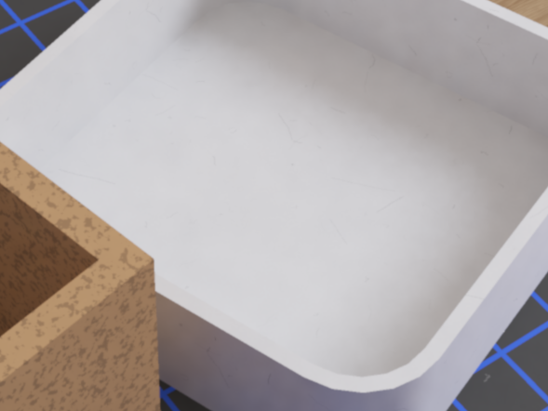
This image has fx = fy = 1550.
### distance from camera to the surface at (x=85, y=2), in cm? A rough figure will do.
68 cm

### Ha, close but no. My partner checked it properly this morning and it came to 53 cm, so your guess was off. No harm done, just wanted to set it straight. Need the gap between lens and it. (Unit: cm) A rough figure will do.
53 cm

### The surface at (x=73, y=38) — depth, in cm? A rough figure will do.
46 cm

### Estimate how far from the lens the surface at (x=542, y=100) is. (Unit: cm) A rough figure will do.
48 cm

